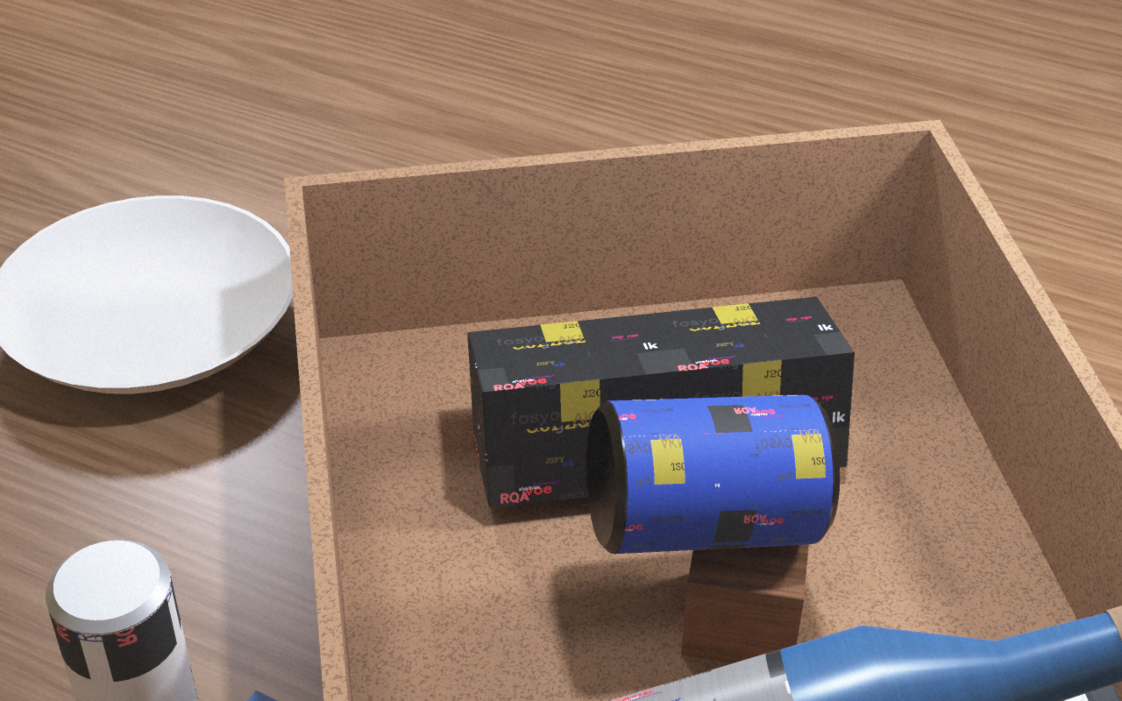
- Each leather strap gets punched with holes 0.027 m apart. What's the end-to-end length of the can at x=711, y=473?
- ~0.124 m
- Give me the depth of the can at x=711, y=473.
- ~0.775 m
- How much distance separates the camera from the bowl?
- ~1.066 m
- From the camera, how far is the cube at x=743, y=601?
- ~0.816 m
